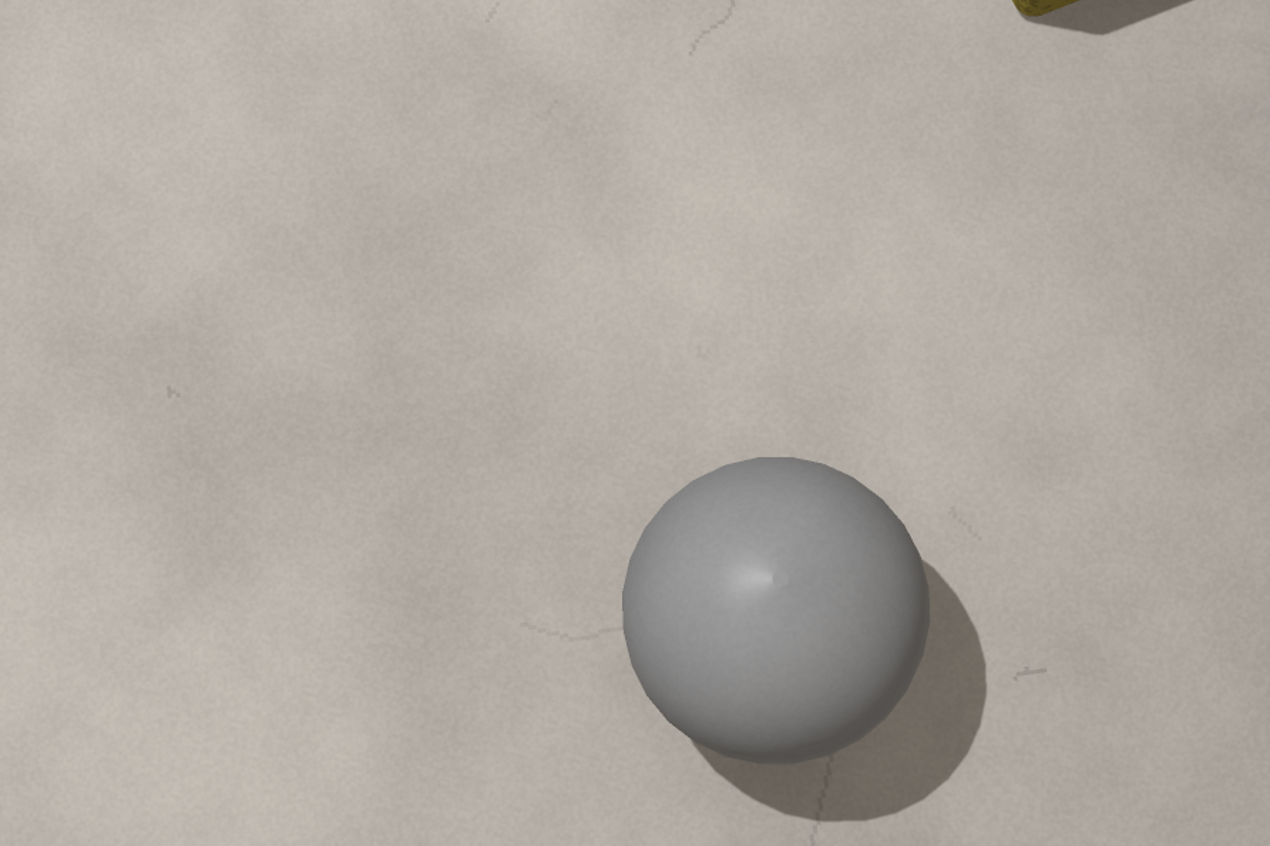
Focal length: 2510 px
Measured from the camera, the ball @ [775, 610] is 32.8 cm away.
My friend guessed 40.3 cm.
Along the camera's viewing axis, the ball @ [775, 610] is 32.8 cm out.
